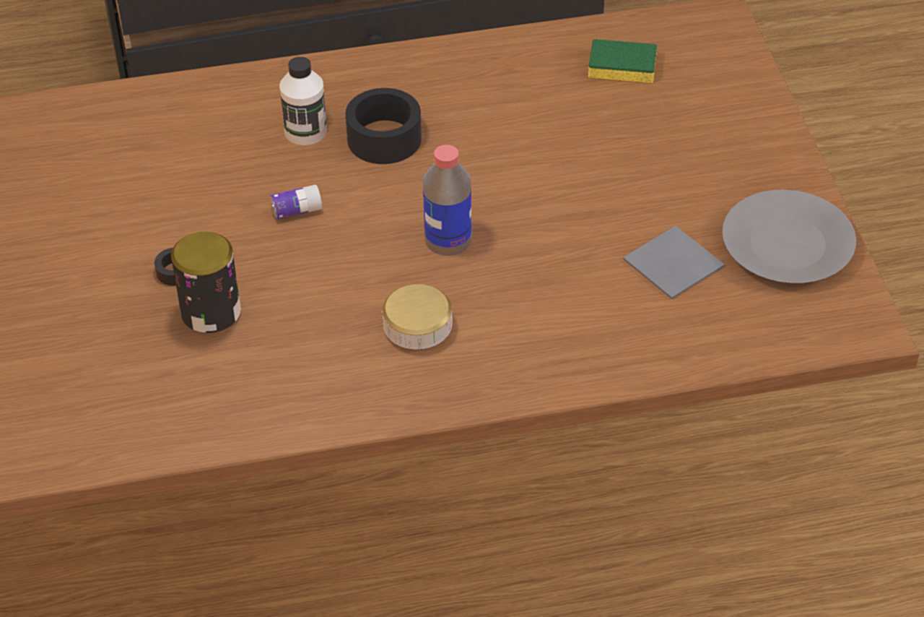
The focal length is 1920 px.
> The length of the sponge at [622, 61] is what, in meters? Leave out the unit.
0.09
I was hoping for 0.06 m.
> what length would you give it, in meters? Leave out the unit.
0.09
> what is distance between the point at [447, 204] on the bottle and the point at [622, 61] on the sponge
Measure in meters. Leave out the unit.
0.43
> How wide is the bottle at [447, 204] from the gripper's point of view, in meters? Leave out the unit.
0.06
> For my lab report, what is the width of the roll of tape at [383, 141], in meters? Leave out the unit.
0.1
